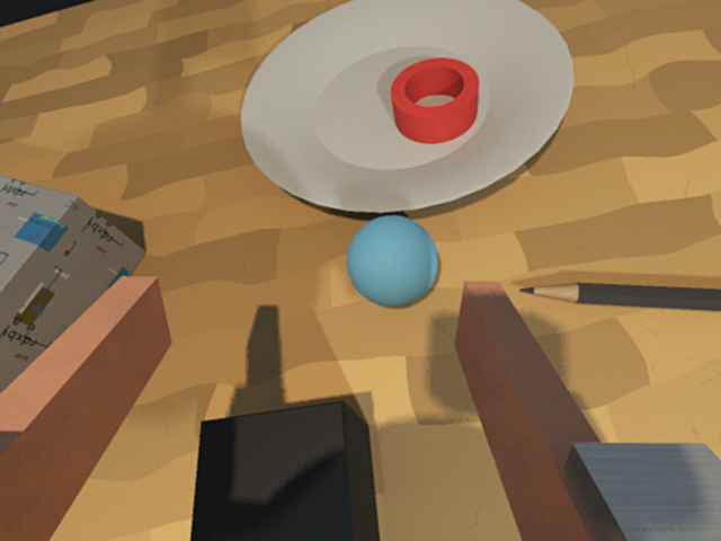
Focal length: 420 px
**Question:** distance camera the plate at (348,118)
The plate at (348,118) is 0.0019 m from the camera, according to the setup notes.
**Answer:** 0.0019 m can't be right. It looks like about 0.258 m.

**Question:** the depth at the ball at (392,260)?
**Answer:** It's 0.165 m away.

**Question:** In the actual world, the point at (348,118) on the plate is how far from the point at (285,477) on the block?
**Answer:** approx 0.204 m

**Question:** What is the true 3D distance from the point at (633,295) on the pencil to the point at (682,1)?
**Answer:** They're about 0.214 m apart.

